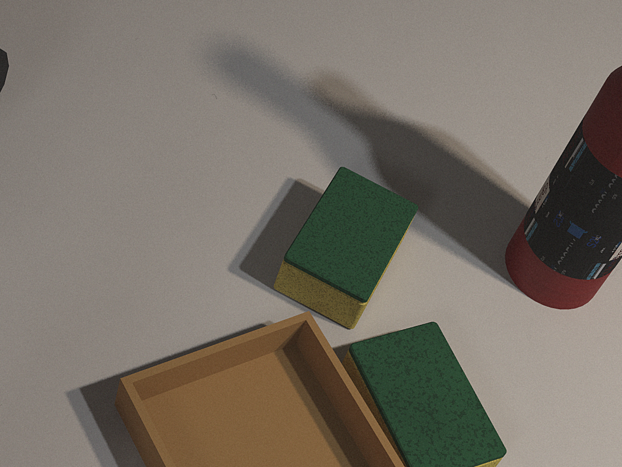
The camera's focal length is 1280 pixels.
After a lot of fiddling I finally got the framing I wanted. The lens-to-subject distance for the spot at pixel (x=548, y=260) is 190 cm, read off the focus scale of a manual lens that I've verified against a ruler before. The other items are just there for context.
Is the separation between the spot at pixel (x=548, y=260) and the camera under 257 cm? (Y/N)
Y
